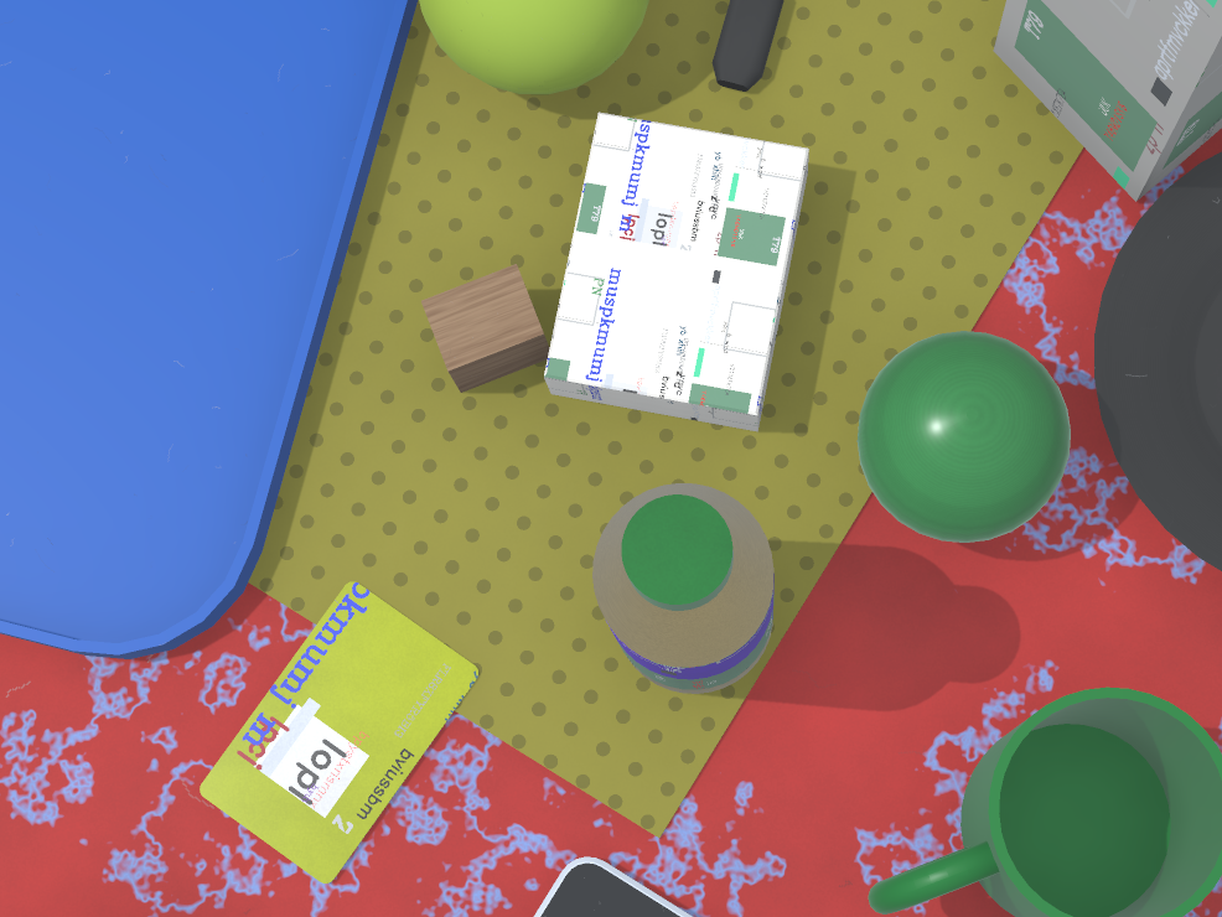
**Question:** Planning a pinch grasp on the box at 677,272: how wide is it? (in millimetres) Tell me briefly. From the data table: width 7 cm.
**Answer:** 70 mm wide.

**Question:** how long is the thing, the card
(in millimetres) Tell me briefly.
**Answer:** 86 mm.

